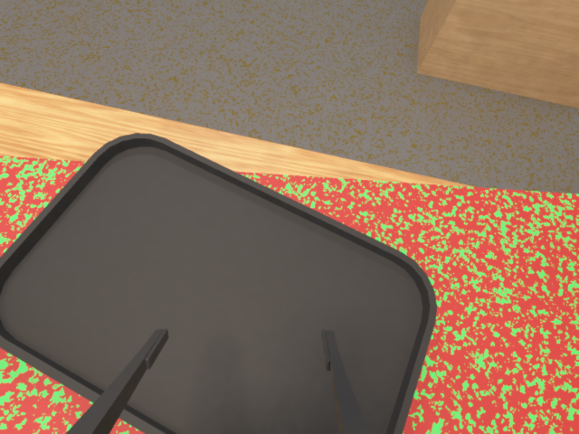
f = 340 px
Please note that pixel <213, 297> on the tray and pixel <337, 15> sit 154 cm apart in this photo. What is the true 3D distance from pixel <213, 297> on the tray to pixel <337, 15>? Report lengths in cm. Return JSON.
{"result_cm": 154}
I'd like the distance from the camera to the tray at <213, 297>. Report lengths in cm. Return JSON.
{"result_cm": 22}
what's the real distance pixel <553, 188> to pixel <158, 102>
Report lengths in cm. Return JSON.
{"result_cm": 141}
